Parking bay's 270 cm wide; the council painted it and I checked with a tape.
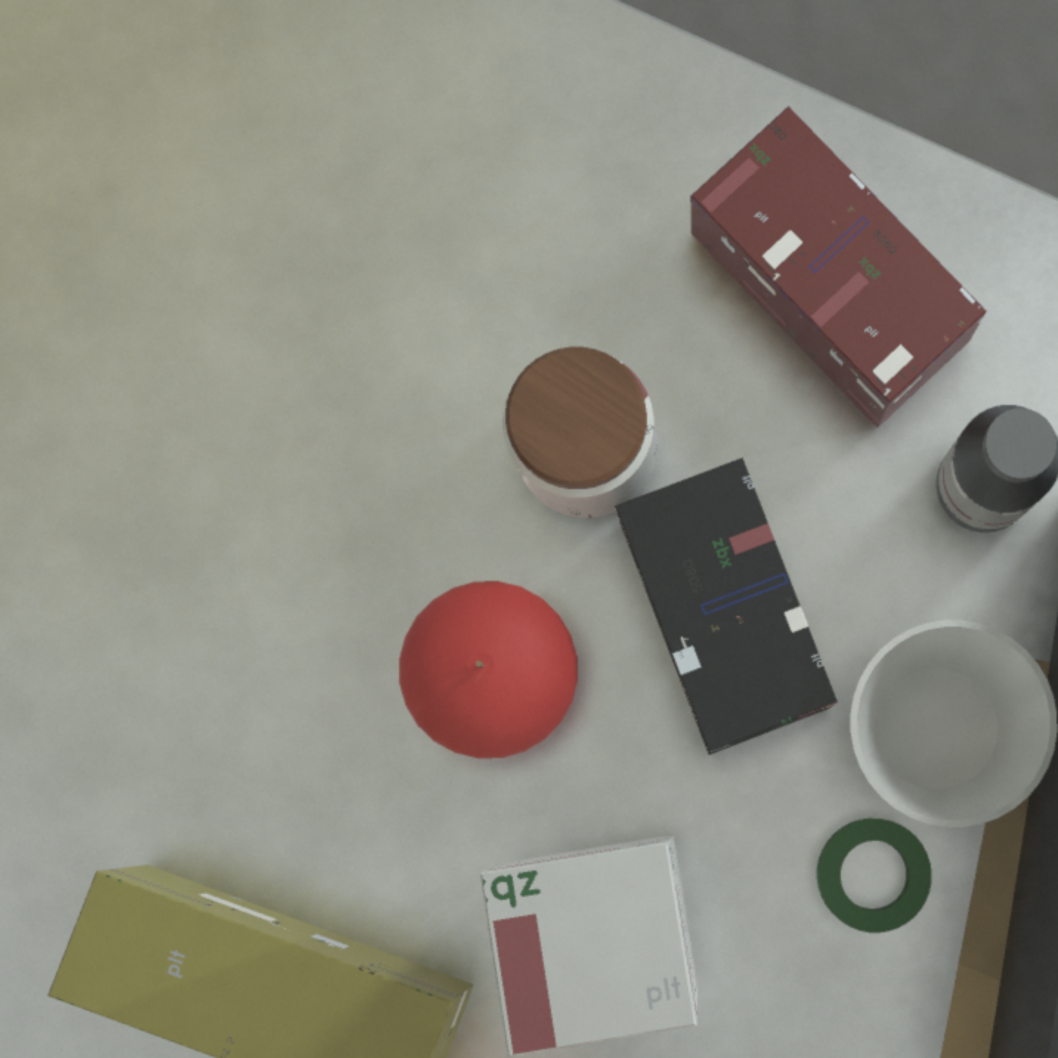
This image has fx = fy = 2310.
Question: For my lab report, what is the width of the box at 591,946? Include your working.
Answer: Distance: about 88.5 cm
Edge pixels: (493, 962), (687, 929)
Size in the image = sqrt((687 - 493)^2 + (962 - 929)^2) = 197 px
Actual size = distance * size in the image / focal length = 88.5 * 197 / 2310 = 7.5 cm
